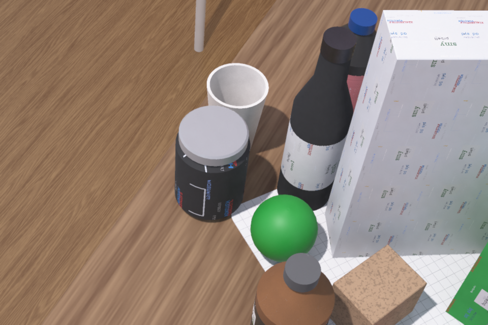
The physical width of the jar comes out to 7.3 cm.
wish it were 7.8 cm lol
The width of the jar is 7.3 cm.
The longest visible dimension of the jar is 12.4 cm.
